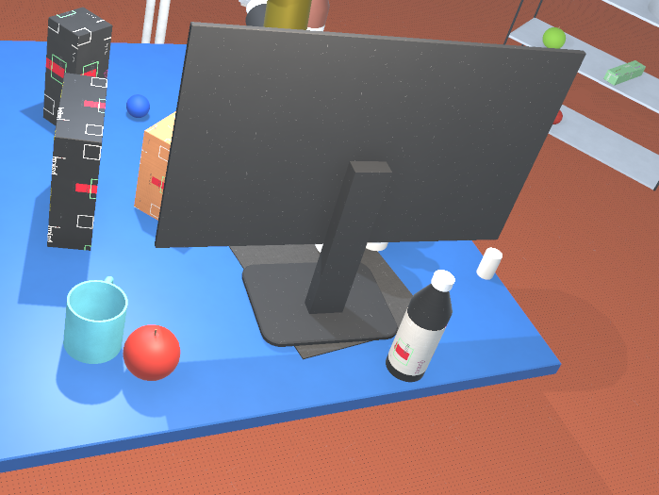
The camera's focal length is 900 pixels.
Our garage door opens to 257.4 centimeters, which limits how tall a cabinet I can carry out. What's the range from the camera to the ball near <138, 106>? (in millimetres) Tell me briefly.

I'd say 1642 millimetres.

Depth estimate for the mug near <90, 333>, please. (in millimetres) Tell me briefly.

About 1176 millimetres from the camera.

